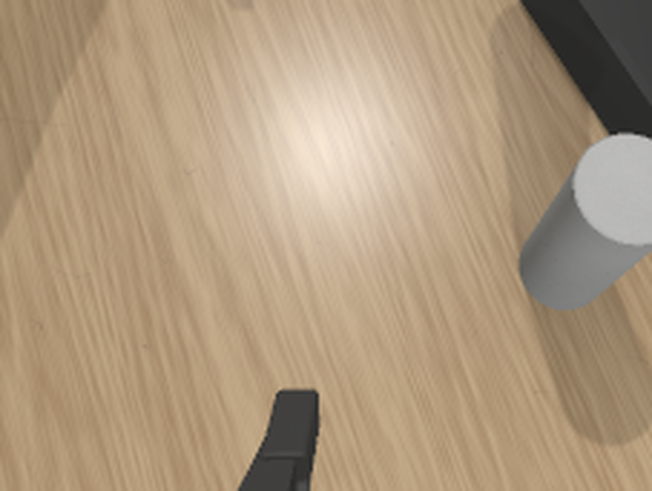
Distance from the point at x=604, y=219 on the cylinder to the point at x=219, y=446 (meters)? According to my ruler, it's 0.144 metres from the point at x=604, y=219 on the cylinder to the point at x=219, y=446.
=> 0.144 metres, as you mentioned.
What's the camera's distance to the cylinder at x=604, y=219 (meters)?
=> 0.216 metres from the camera.
